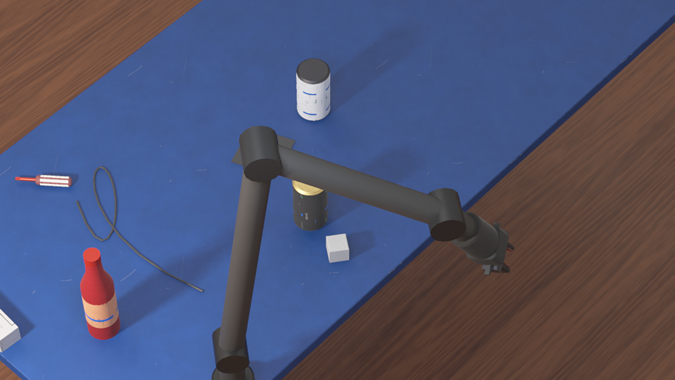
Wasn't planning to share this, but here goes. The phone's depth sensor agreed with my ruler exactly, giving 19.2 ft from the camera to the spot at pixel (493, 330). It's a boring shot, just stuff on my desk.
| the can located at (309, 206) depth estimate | 15.9 ft |
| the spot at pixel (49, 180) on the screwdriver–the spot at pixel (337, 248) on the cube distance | 2.6 ft |
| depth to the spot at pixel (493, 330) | 19.2 ft |
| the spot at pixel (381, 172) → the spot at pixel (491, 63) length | 1.6 ft |
